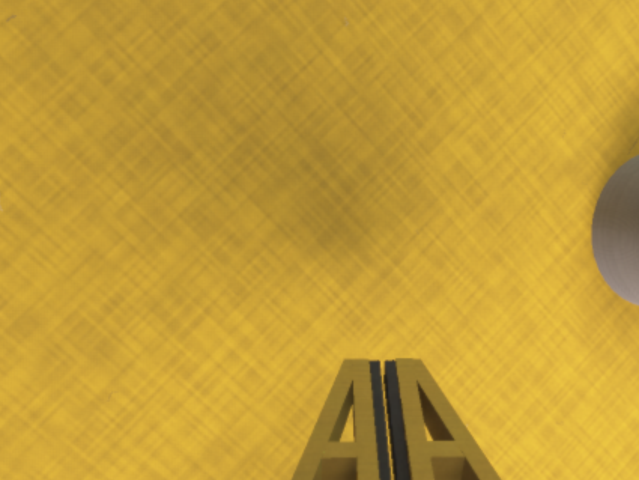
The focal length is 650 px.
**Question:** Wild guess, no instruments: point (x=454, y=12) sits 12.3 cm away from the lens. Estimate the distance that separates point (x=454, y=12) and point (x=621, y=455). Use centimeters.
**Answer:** 12.7 cm

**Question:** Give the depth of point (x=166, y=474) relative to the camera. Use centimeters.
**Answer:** 14.9 cm

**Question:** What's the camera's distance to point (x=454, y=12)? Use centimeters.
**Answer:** 15.5 cm

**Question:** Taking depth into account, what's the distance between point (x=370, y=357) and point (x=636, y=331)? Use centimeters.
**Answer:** 7.6 cm

